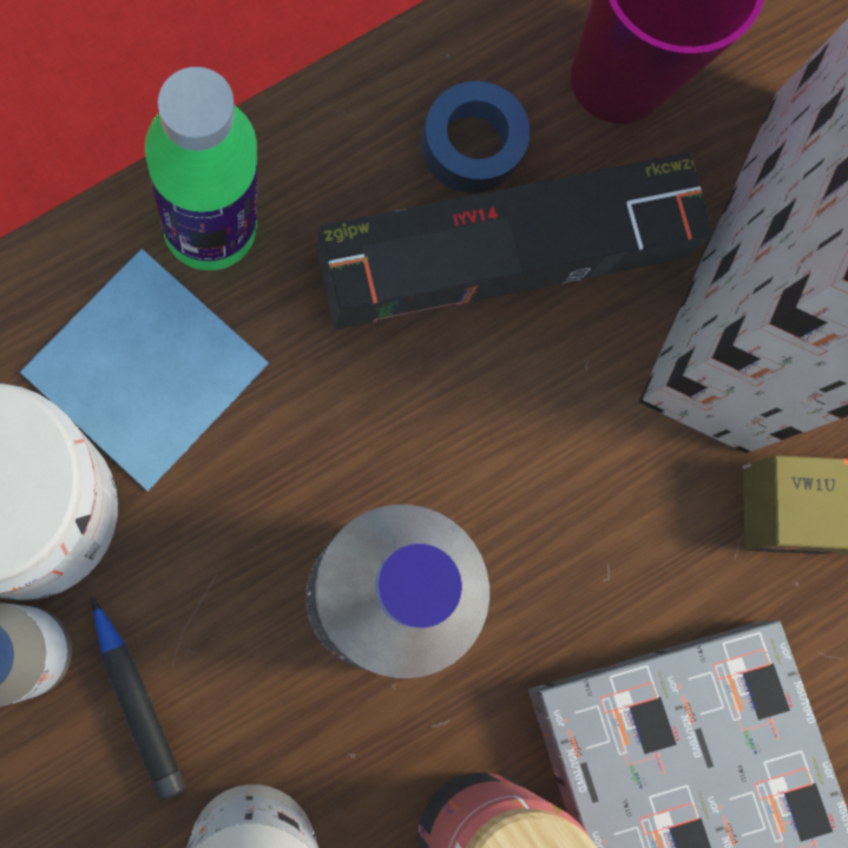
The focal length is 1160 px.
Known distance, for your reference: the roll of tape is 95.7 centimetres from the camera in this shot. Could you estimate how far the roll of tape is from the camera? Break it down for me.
Depth ≈ 95.7 cm (from the question)
No estimate is needed, so the answer is 95.7 cm.
